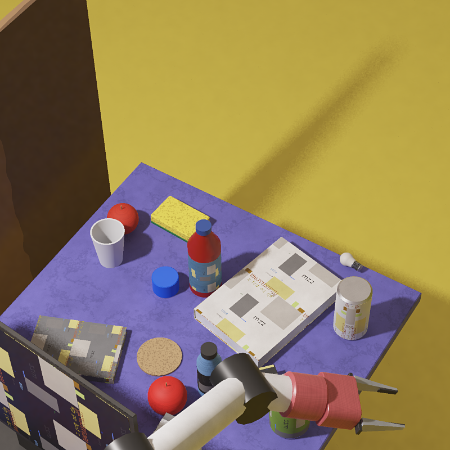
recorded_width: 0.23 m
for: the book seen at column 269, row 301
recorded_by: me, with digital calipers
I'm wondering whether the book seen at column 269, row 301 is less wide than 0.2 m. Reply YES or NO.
NO
